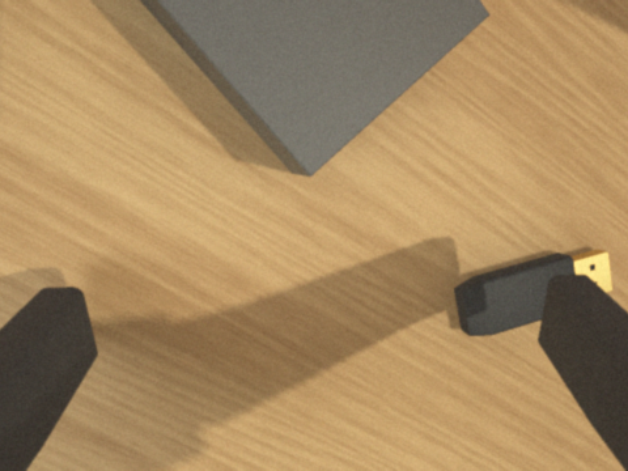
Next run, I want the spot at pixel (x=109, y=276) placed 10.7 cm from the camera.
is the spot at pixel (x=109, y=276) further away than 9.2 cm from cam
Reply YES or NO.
YES.
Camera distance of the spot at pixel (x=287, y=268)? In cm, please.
Approximately 13.8 cm.
